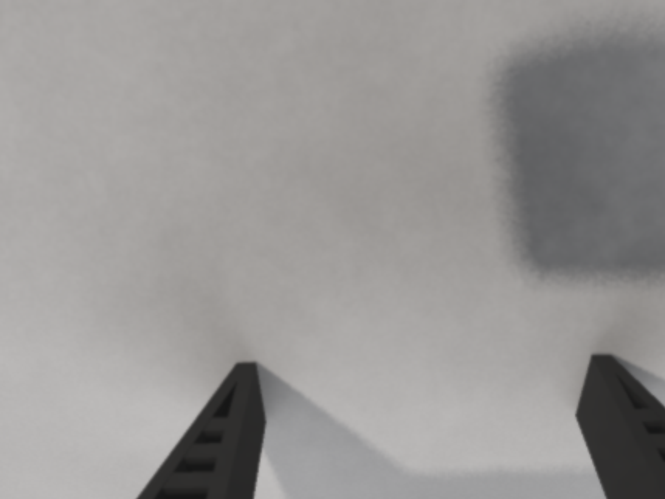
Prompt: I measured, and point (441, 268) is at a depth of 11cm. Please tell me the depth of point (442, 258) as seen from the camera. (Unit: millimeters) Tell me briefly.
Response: 109 millimetres.

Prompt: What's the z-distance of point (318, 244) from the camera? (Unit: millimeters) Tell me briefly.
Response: 108 millimetres.

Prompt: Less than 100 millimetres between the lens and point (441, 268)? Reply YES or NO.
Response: NO

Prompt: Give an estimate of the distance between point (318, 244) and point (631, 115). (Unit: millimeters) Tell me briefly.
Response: Straight line: 59 millimetres.

